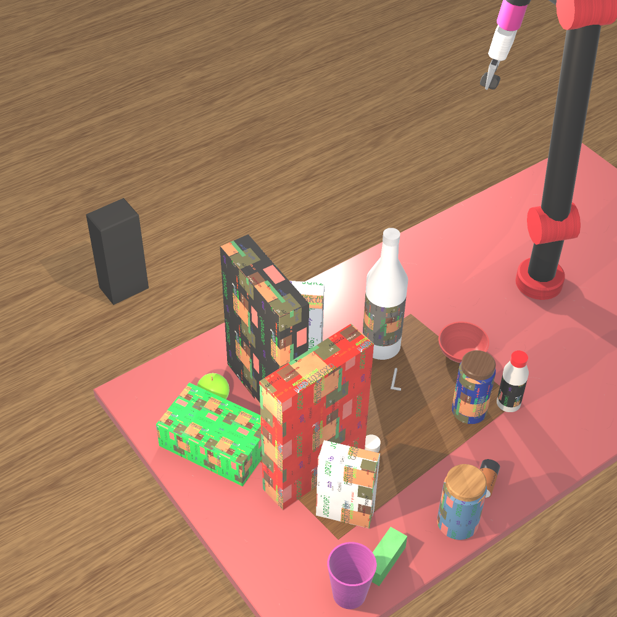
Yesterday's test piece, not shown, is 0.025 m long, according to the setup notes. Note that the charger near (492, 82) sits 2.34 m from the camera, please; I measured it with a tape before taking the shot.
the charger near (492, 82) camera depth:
2.34 m.
